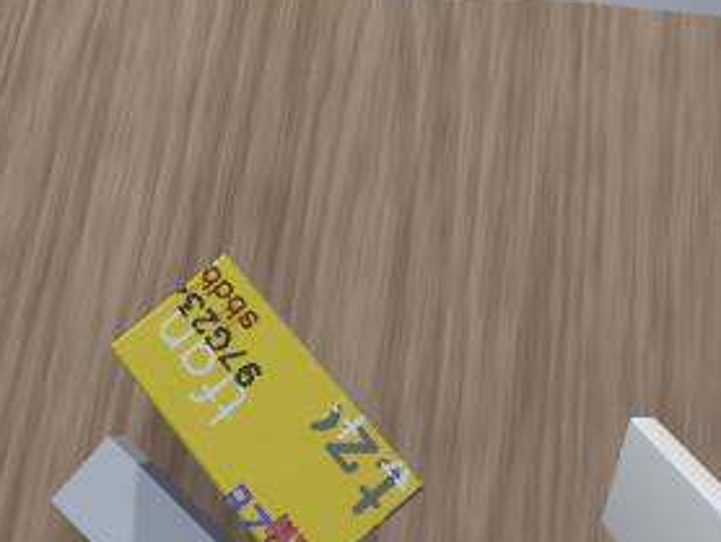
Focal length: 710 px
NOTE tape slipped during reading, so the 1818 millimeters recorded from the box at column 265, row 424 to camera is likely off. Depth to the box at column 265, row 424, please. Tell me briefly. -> About 174 millimeters from the camera.
